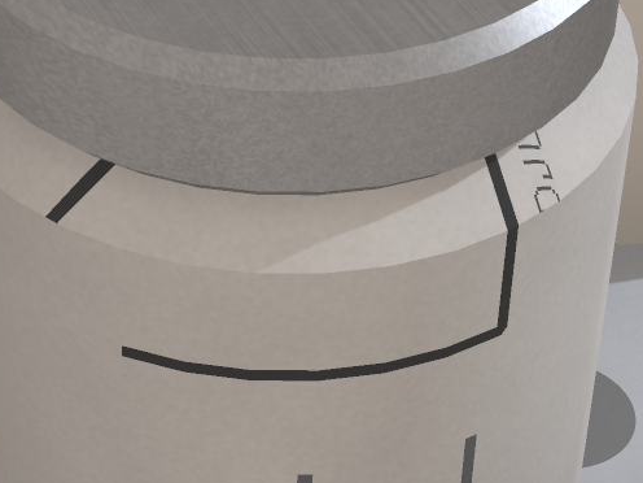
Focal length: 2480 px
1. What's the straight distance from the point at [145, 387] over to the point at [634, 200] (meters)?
0.125
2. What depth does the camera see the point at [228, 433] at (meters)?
0.233
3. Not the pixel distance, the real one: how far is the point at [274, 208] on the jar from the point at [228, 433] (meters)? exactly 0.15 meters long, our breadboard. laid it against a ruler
0.025
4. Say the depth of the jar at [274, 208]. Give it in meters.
0.221
